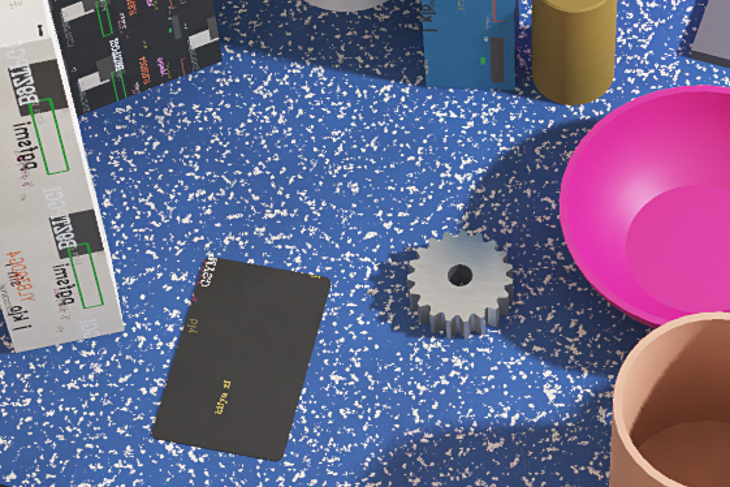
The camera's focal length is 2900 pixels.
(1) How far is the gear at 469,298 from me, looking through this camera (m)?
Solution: That's 1.162 metres.
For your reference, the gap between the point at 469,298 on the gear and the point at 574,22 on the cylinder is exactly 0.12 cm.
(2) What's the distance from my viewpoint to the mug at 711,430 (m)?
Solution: Its depth is about 1.137 metres.
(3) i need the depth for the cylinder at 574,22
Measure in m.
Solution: Around 1.173 metres.
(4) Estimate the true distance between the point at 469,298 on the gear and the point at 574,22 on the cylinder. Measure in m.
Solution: Roughly 0.12 metres. The 0.12 cm figure must have the wrong number or unit.
